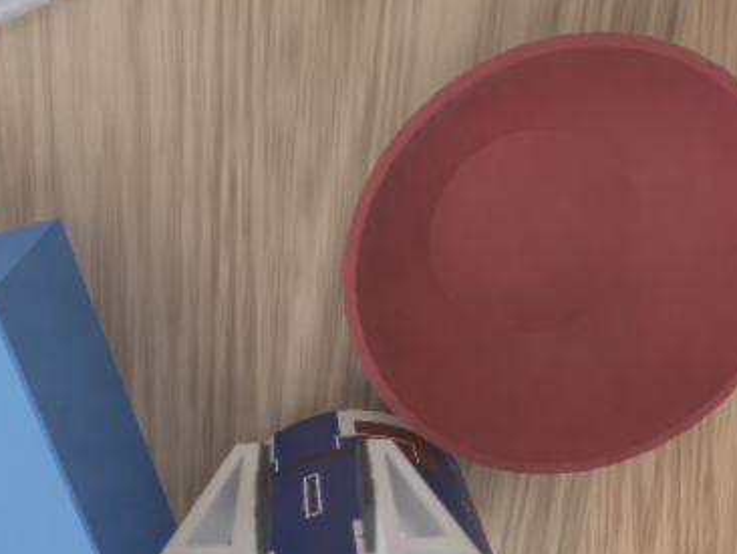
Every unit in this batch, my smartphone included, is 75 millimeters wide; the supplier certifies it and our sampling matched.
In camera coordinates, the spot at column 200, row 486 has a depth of 246 millimeters.
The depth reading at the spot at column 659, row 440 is 215 millimeters.
